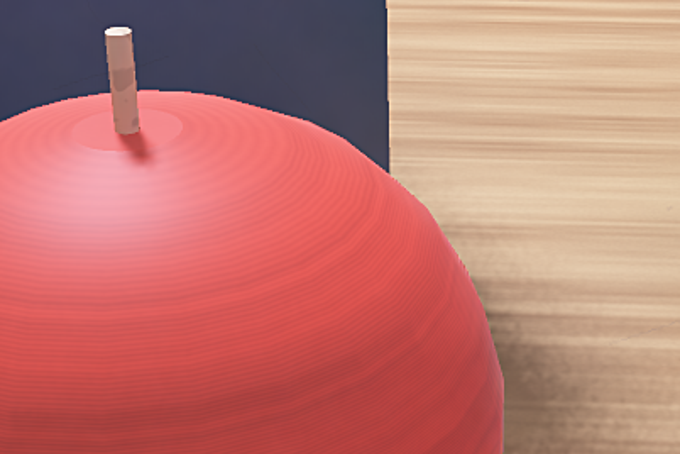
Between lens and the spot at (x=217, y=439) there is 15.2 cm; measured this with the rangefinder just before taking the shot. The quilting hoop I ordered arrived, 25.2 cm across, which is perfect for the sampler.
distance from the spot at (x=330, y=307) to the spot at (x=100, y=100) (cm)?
It comes to 4 cm.

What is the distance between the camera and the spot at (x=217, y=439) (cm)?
15.2 cm.

